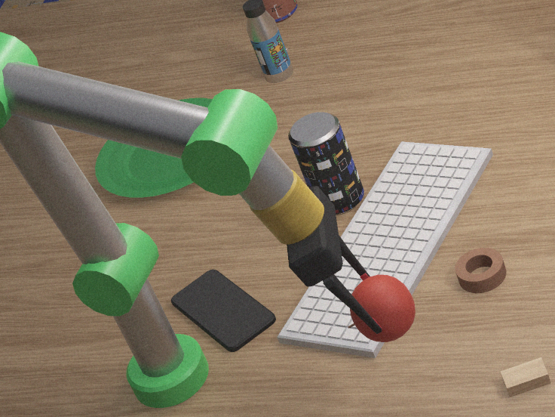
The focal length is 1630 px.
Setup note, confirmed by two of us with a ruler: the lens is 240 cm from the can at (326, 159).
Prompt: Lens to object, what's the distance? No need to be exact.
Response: 240 cm.

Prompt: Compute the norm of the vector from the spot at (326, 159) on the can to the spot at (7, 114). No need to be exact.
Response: 59 cm.

